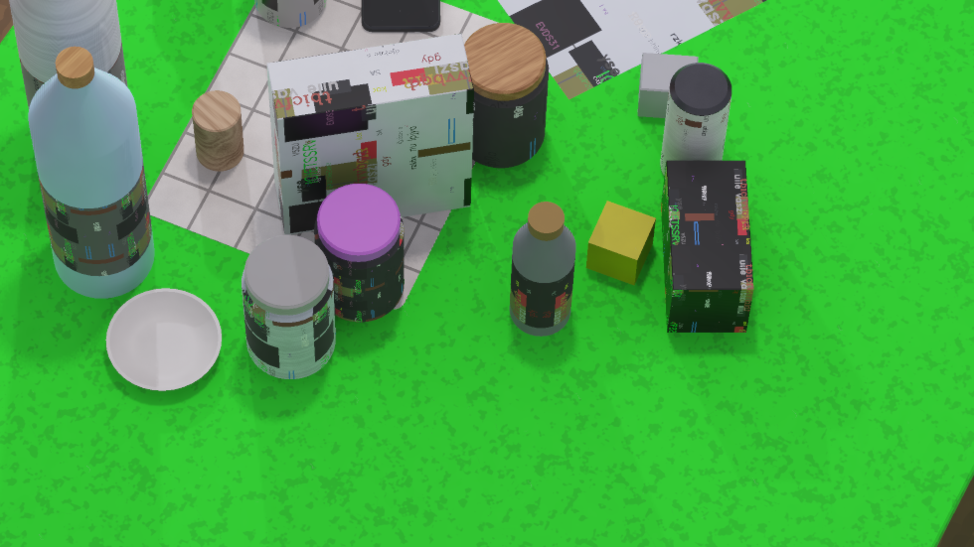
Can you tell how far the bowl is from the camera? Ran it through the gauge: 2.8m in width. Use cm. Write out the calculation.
2.8m can't be right, so I'll go by the picture.
Physical size ≈ 9.8 cm
Edge pixels: (106, 339), (221, 339)
Size in pixels = 221 - 106 = 115 px
Focal length ≈ 3470 px
Distance from the camera = focal length · physical size / size in pixels = 3470 · 9.8 / 115 = 295.7 cm
